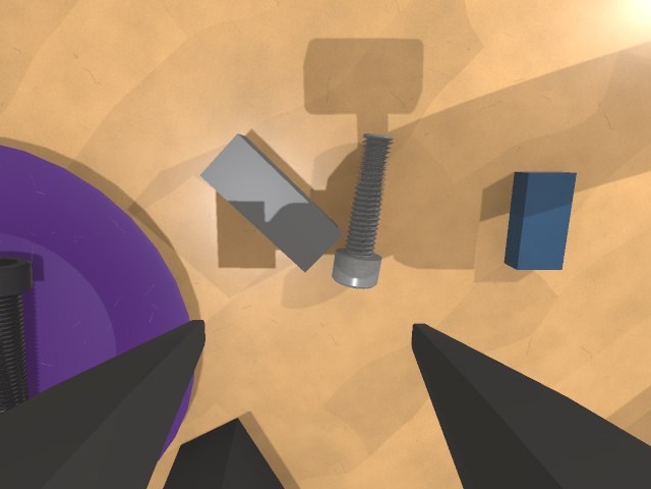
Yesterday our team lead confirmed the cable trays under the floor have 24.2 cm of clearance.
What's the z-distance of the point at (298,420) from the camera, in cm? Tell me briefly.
The camera is separated from the point at (298,420) by 24.4 cm.

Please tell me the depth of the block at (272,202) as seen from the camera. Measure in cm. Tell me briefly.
The block at (272,202) is at a depth of 18.5 cm.

